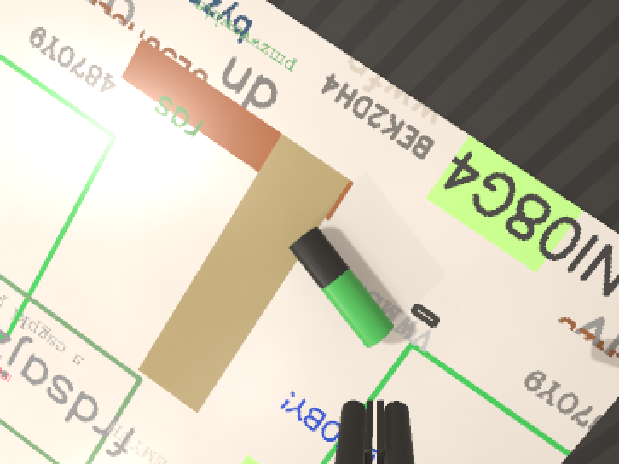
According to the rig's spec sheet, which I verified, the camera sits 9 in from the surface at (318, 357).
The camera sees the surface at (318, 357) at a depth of 9 in.
